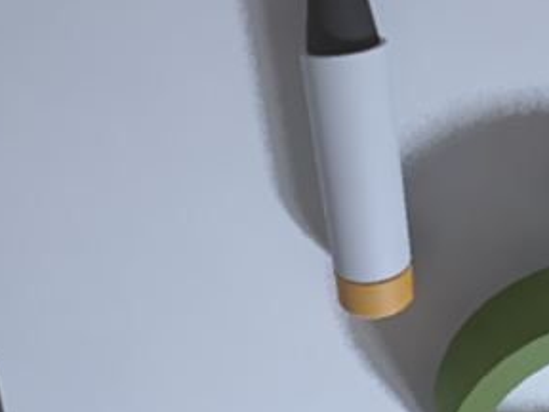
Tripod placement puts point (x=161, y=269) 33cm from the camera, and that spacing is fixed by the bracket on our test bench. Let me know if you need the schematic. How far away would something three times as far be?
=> That would be 99cm.
